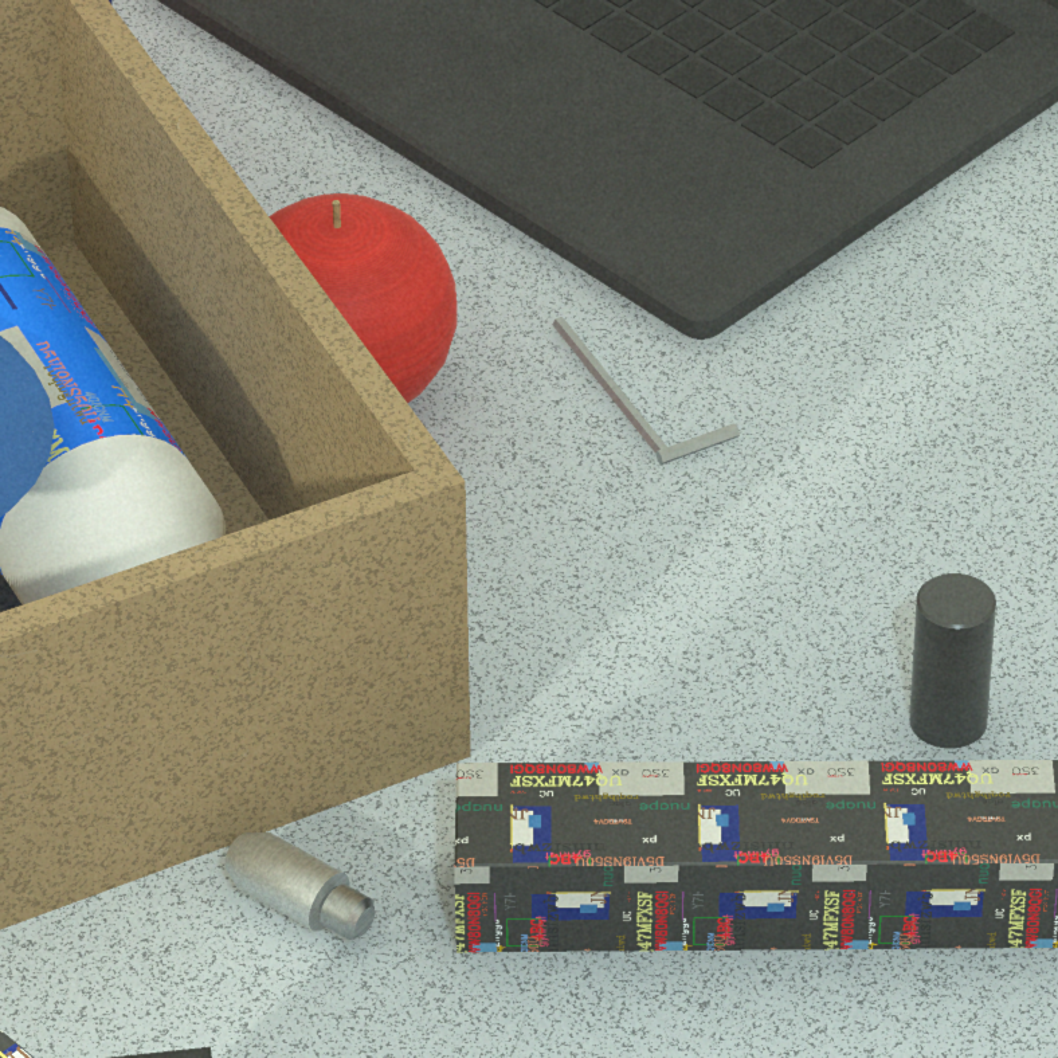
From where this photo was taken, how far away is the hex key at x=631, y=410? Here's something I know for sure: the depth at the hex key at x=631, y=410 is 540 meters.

It looks closer to 1.86 meters, so I'd double-check that 540 meters.

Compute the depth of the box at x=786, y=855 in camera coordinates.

About 1.66 meters.

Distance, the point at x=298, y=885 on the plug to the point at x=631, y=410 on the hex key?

About 0.26 meters.

